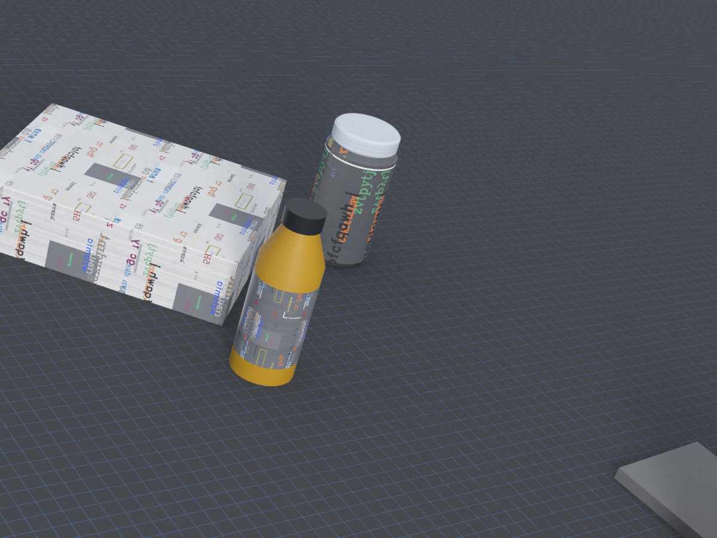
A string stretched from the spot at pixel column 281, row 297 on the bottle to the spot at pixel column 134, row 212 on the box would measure 16 cm.
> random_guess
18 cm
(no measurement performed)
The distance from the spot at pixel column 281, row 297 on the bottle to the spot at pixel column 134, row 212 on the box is 16 cm.
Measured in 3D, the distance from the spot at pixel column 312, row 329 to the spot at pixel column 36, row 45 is 52.7 cm.
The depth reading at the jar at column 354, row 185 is 121.9 cm.
